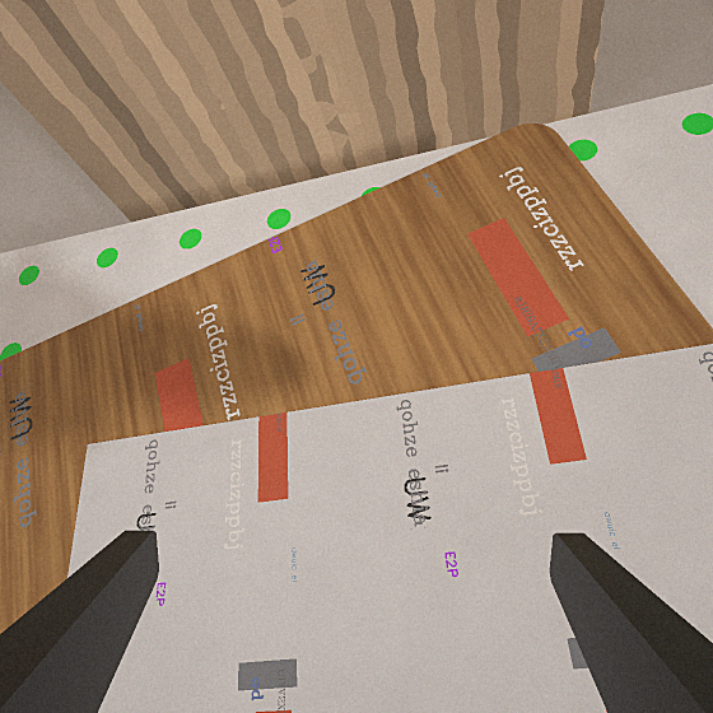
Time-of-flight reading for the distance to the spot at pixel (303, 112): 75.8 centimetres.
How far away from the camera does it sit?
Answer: 75.8 centimetres
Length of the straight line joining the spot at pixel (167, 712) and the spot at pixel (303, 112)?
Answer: 69 centimetres
